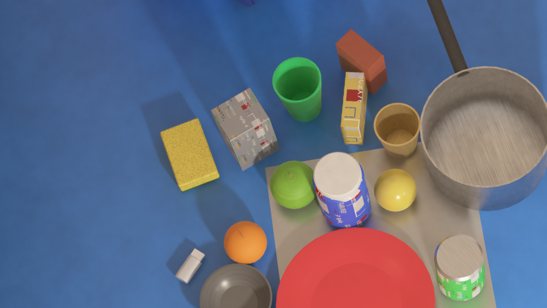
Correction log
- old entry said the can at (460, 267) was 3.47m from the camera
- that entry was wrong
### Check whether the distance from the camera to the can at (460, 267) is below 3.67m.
yes

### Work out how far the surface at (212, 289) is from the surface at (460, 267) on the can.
I'd say 0.4m.

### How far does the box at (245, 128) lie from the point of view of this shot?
It's roughly 2.62m from the lens.

